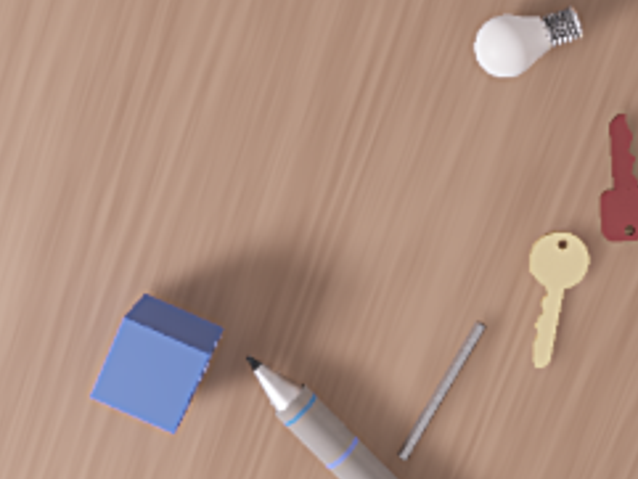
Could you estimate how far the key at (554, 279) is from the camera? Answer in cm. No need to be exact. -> Estimated at 39 cm.
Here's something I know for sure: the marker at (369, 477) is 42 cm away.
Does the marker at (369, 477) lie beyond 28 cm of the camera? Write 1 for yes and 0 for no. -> 1
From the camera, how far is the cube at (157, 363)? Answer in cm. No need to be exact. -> That's 40 cm.
